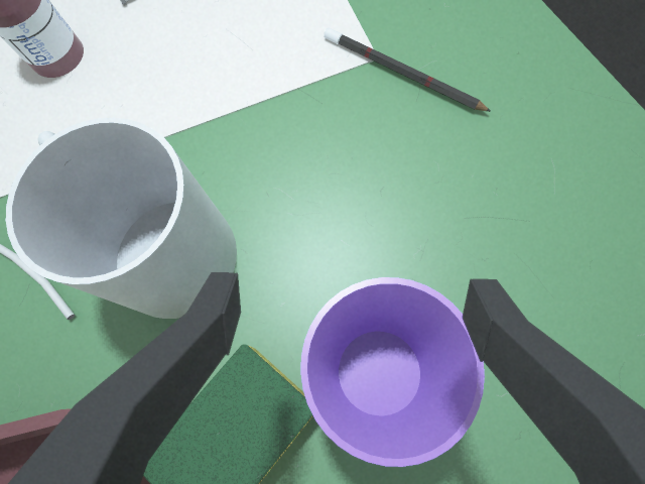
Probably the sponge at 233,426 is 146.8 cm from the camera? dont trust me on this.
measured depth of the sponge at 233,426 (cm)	25.5
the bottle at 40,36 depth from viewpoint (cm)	33.5
